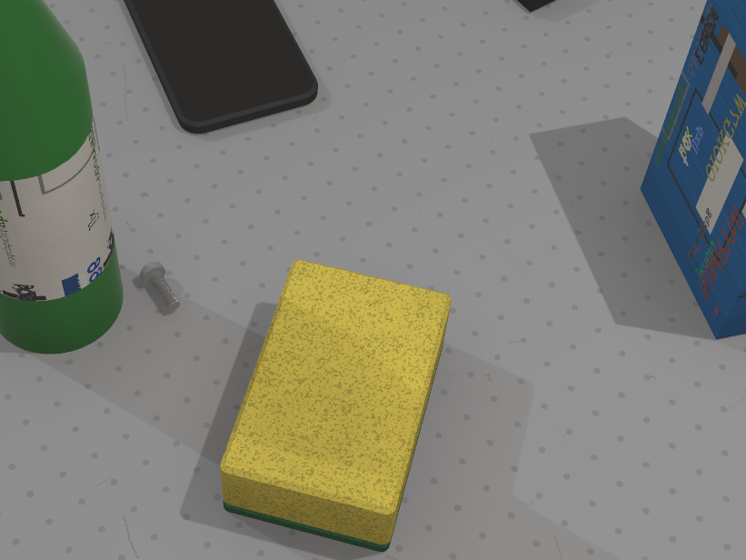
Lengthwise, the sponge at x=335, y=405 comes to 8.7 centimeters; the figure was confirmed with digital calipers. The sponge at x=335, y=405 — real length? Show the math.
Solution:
Real size = 8.7 cm, as given
There's nothing to calculate: the length is 8.7 cm.
